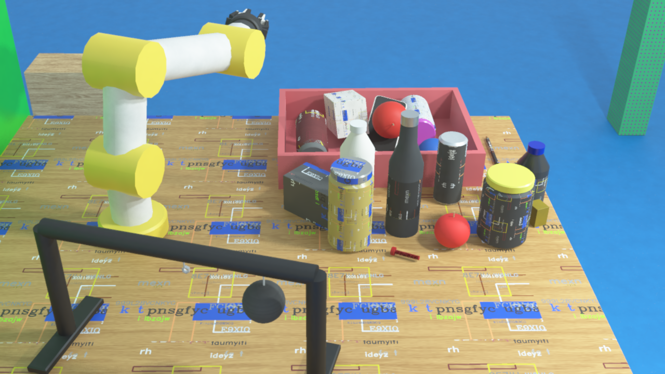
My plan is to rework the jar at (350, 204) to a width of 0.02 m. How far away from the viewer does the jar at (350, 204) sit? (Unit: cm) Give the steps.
Actual span: about 7.3 cm
Edge pixels: (328, 204), (372, 205)
Apparent span = sqrt((372 - 328)^2 + (205 - 204)^2) = 44 px
Focal length: about 760 px
Depth = focal length * actual span / apparent span = 760 * 7.3 / 44 = 126.1 cm
